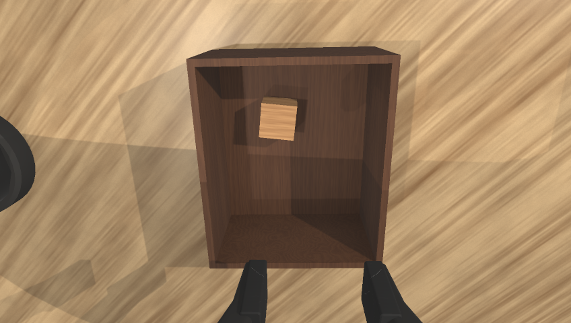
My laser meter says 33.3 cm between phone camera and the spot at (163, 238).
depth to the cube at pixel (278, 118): 26.2 cm
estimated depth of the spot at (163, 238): 33.3 cm
